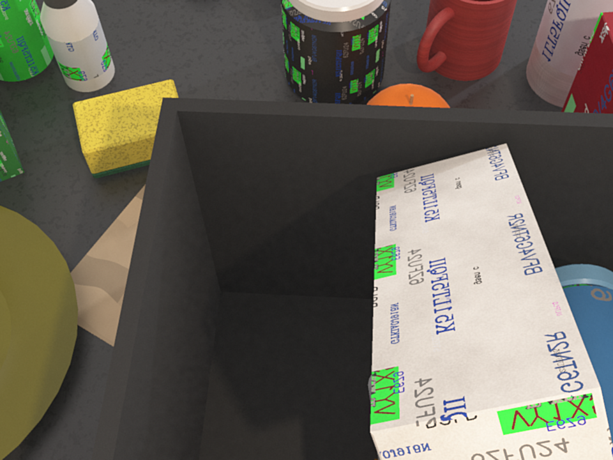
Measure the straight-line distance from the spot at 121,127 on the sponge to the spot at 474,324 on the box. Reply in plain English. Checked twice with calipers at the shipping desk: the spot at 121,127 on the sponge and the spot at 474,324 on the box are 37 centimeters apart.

A string stretched from the spot at 121,127 on the sponge to the spot at 474,324 on the box would measure 37 centimeters.

